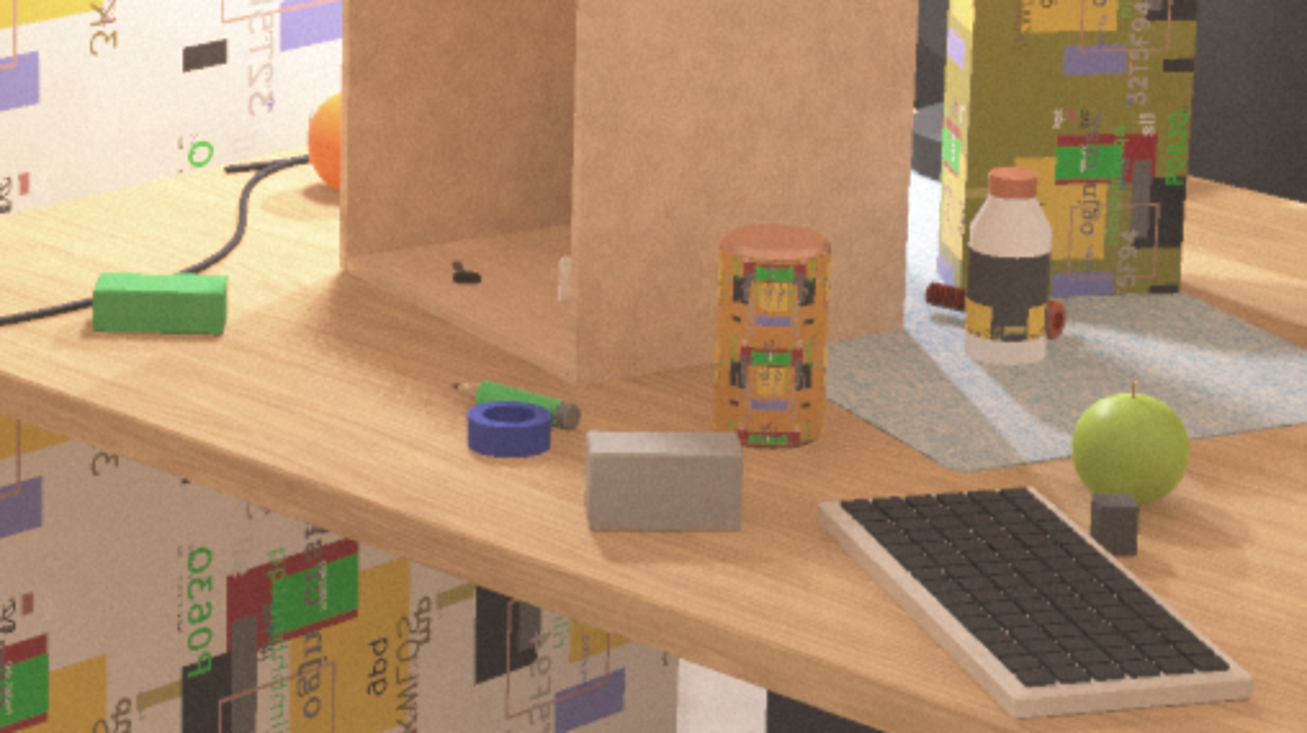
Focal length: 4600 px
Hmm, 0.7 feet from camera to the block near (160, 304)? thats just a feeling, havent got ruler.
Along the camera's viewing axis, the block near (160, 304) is 9.5 feet out.
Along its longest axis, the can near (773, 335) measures 0.4 feet.
